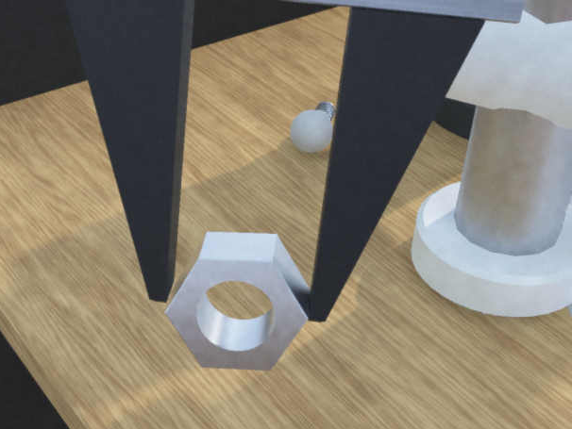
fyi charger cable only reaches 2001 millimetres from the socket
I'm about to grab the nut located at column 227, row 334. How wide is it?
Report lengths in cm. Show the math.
Depth ≈ 25.1 cm
Opposite edges: (170, 297), (308, 304)
Size in the image = √((308 - 170)² + (304 - 297)²) = 138 px
Focal length ≈ 980 px
Real size = depth × size in the image / focal length = 25.1 × 138 / 980 = 3.5 cm
